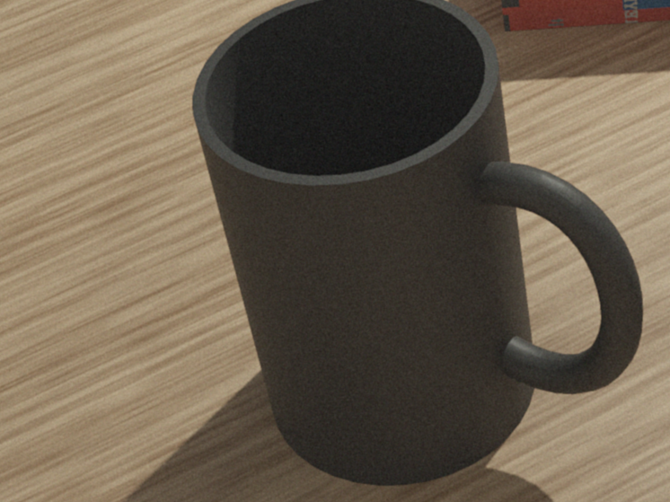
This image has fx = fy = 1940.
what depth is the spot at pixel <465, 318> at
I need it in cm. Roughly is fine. ~46 centimetres.
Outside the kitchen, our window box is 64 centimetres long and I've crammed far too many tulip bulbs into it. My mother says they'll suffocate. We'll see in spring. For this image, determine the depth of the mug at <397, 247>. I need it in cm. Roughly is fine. ~43 centimetres.
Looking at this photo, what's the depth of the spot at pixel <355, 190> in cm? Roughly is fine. ~42 centimetres.
